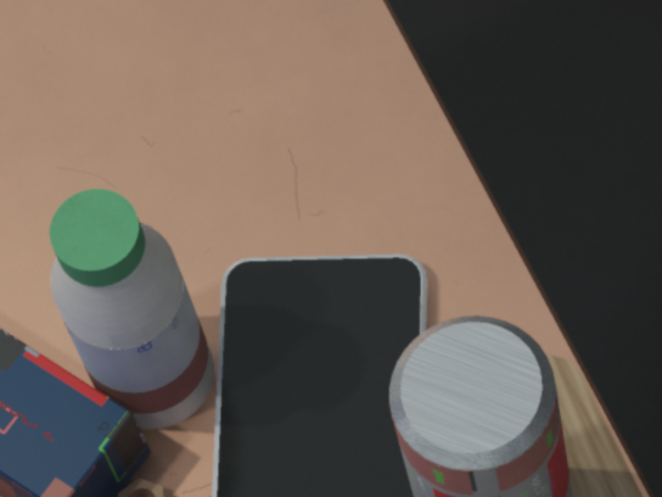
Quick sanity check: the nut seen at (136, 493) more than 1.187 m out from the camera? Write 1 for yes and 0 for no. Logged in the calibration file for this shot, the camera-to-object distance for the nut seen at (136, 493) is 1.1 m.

0

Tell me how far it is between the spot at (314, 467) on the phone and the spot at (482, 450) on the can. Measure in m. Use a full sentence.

The direct distance between the spot at (314, 467) on the phone and the spot at (482, 450) on the can works out to 0.133 m.

